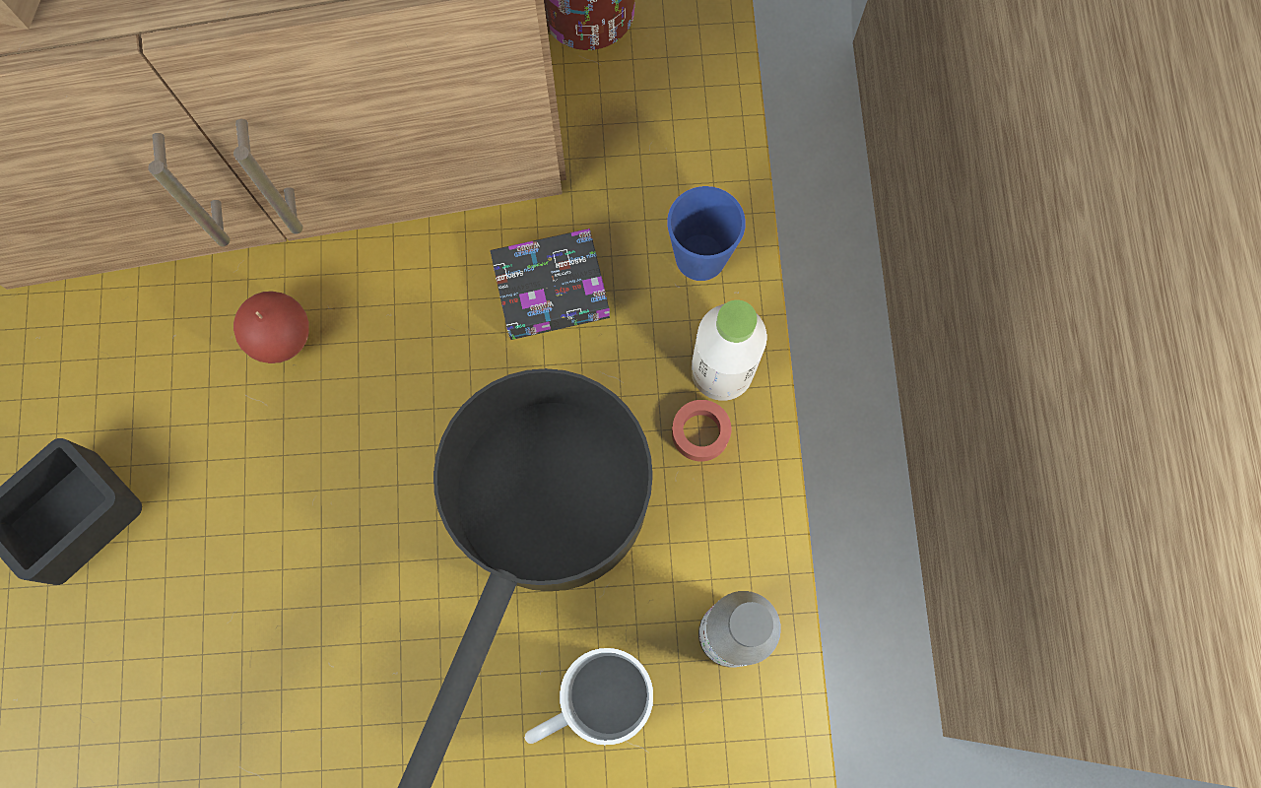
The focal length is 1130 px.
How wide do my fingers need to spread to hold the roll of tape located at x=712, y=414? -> 4.9 cm
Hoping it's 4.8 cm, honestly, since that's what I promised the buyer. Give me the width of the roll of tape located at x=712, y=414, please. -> 4.9 cm
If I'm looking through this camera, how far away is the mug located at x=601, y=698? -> 92.5 cm
